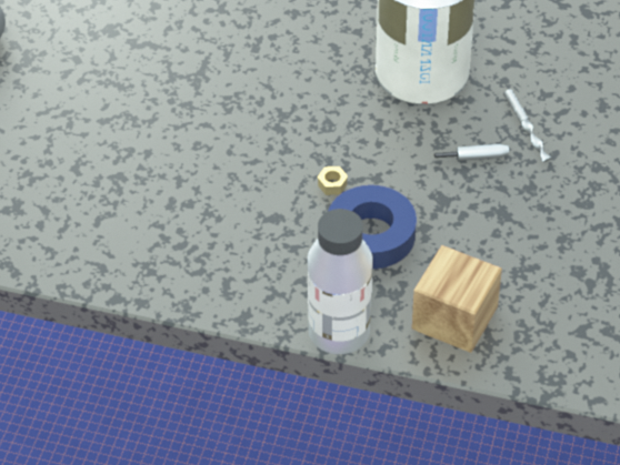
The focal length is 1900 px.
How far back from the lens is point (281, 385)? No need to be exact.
2.3 m
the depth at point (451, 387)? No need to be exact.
1.3 m
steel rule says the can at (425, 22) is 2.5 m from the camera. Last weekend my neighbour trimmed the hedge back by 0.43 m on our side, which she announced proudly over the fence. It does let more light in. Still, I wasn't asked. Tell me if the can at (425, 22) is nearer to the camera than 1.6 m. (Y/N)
N
